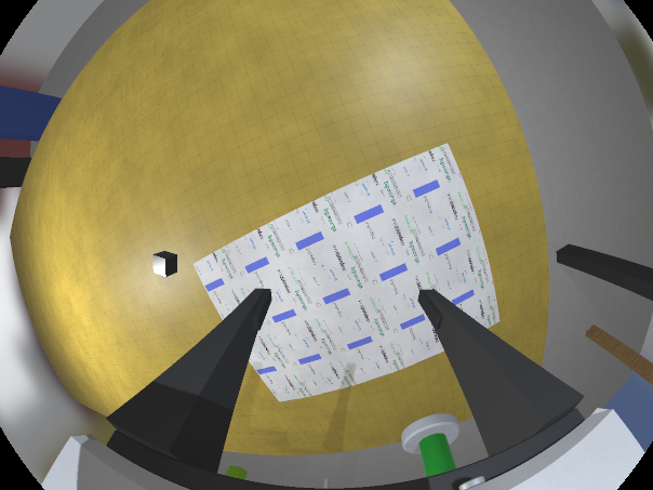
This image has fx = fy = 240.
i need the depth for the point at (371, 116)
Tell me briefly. Roughly 19.5 cm from the viewpoint.
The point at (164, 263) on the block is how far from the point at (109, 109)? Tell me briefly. Straight line: 28.7 cm.
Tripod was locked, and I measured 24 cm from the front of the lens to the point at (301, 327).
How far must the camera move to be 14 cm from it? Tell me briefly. Going by the figure you gave, it's 10 cm.
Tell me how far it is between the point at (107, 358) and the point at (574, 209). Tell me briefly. 236 cm
